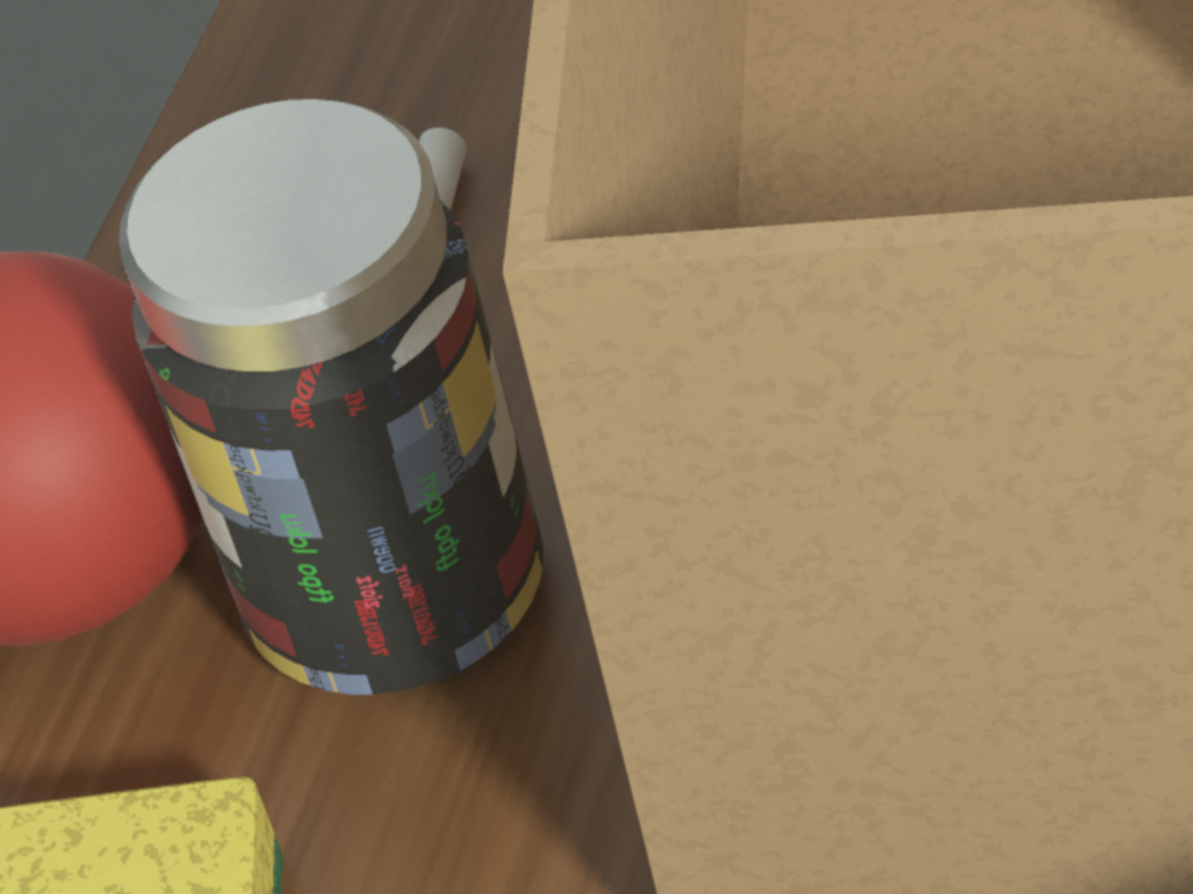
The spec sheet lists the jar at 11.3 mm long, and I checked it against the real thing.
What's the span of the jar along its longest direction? I think there's been a mix-up: it looks like 11.3 centimetres, not 11.3 mm.
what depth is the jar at 54 centimetres
